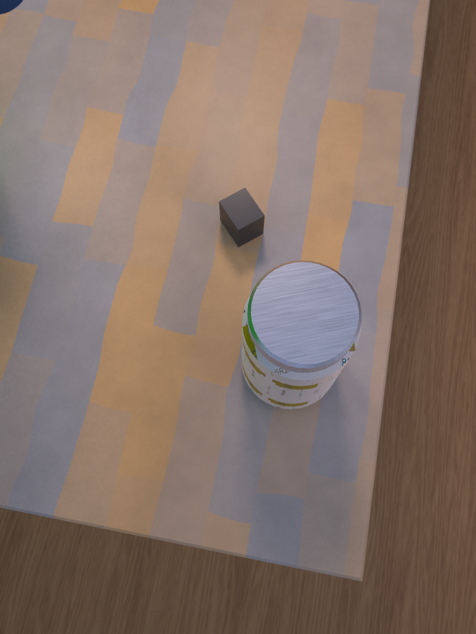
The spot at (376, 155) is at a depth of 0.54 meters.
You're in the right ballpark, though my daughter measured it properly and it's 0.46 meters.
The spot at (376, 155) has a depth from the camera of 0.46 meters.
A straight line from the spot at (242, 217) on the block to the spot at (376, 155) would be 0.12 meters long.
